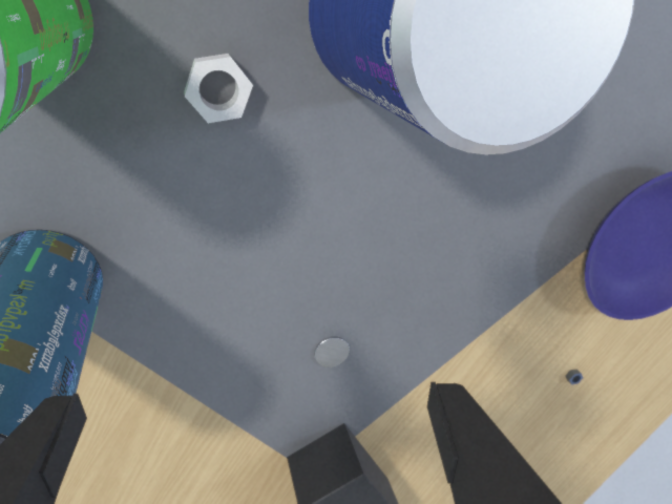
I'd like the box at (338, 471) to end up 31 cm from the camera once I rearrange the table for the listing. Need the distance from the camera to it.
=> 32.2 cm
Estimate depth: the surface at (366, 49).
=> 16.3 cm
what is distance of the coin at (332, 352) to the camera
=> 31.8 cm
